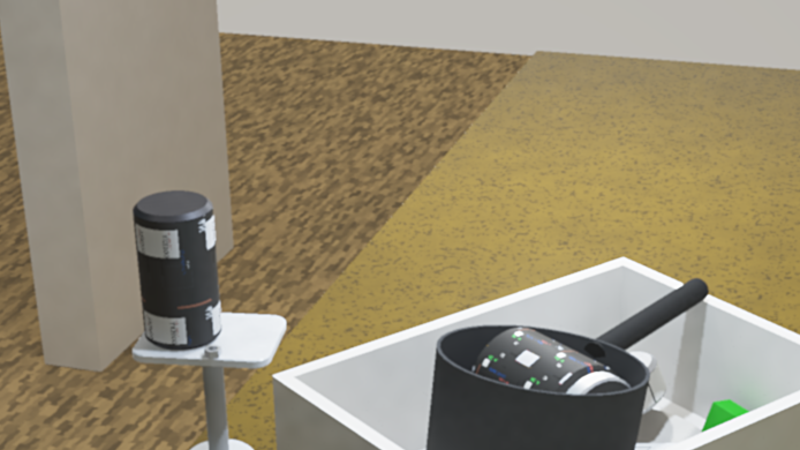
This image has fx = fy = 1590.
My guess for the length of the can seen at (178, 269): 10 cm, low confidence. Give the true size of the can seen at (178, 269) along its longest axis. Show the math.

Depth ≈ 133.4 cm
Endpoints: (171, 190), (184, 349)
Size in the image = √((184 − 171)² + (349 − 190)²) = 160 px
Real size = depth × size in the image / focal length = 133.4 × 160 / 1590 = 13.4 cm
